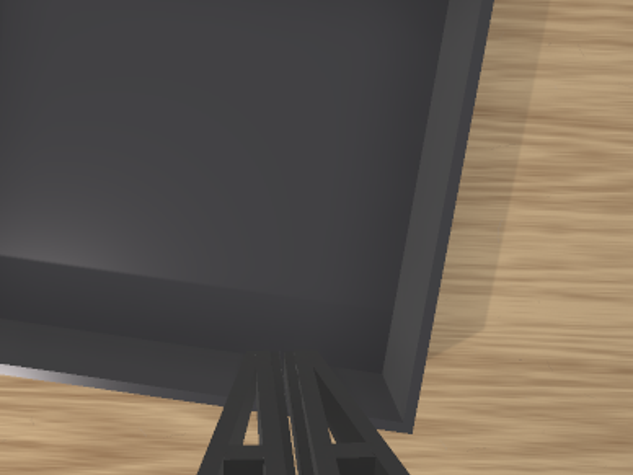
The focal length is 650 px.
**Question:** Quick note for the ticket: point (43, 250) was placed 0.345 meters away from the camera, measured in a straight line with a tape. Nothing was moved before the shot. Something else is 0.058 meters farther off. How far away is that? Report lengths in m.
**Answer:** 0.403 meters

